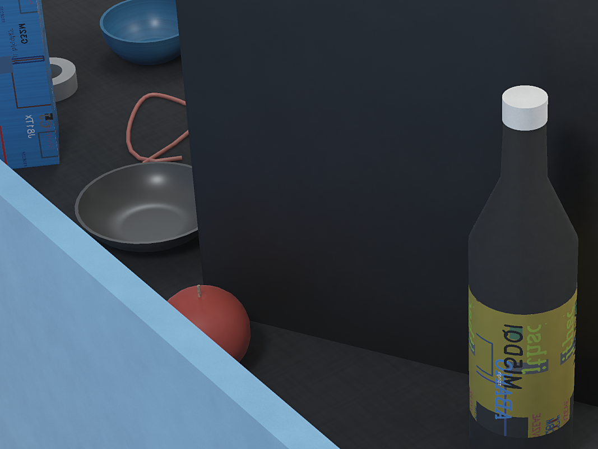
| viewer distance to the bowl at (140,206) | 176.8 cm |
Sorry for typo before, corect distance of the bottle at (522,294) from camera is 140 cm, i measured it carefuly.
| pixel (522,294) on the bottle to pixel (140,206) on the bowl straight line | 53.2 cm |
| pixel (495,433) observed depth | 148 cm |
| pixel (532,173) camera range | 137.1 cm |
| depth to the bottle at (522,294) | 140 cm |
